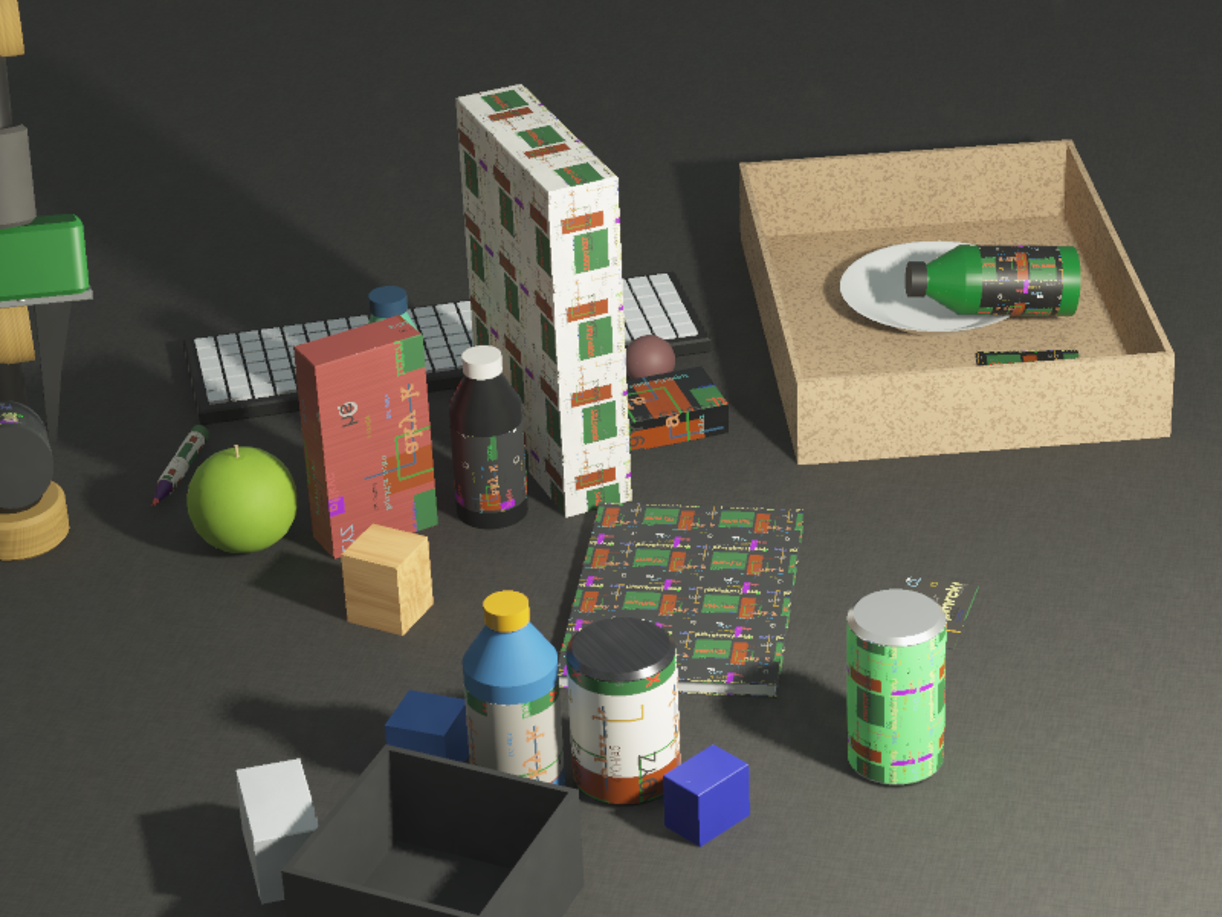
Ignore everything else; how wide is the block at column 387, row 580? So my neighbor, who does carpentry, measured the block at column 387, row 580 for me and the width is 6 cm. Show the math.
Real size = 6.0 cm (from the question)
So the width is 6.0 cm.
